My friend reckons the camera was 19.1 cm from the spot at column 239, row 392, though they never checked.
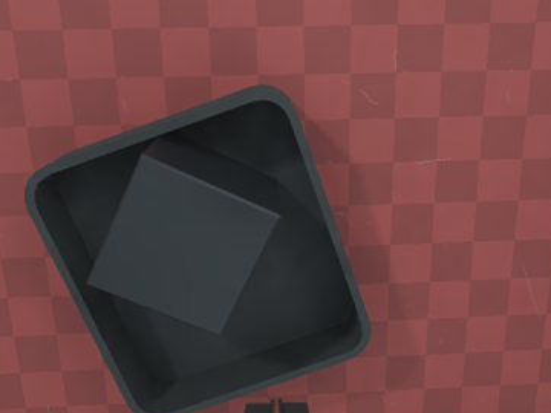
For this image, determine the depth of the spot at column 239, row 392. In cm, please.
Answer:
26.6 cm
